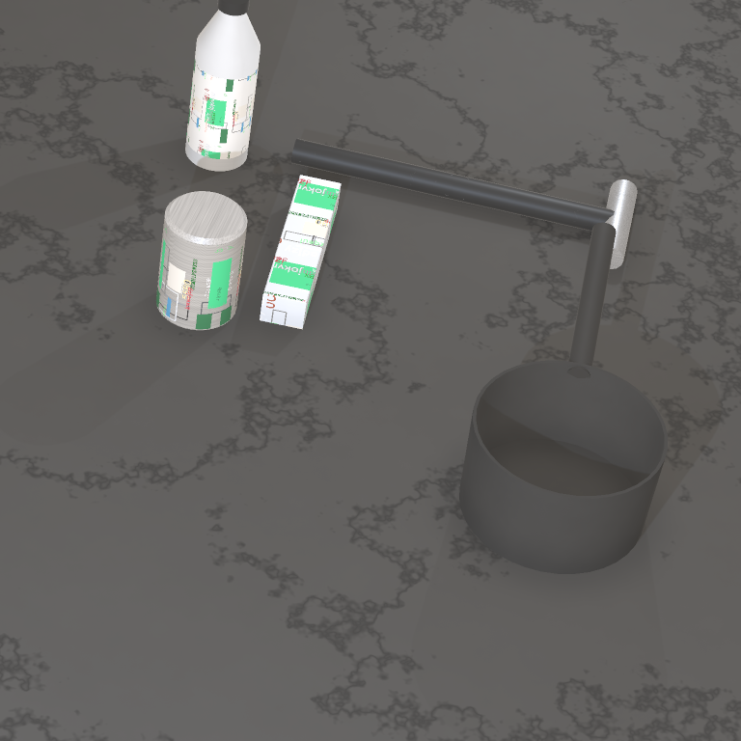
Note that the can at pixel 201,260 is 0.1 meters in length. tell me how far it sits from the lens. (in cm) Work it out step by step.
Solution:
True size = 10.0 cm (from the question)
Endpoints: (194, 329), (208, 192)
Size in pixels = √((208 - 194)² + (329 - 192)²) = 138 px
Focal length ≈ 2810 px
Depth = focal length × true size / size in pixels = 2810 × 10.0 / 138 = 203.6 cm
